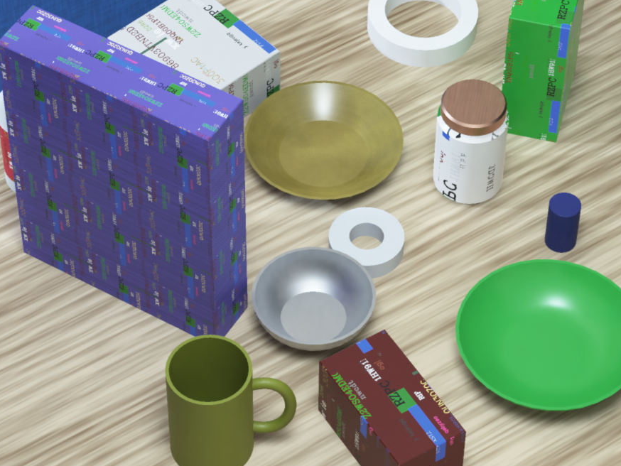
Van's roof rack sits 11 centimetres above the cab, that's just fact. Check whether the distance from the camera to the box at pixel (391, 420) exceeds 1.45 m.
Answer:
Yes
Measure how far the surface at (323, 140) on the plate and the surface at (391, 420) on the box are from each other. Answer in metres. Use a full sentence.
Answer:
Measured in 3D, the distance from the surface at (323, 140) on the plate to the surface at (391, 420) on the box is 0.38 m.
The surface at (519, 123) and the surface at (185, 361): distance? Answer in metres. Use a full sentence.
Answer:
From the surface at (519, 123) to the surface at (185, 361) it is 0.46 m.
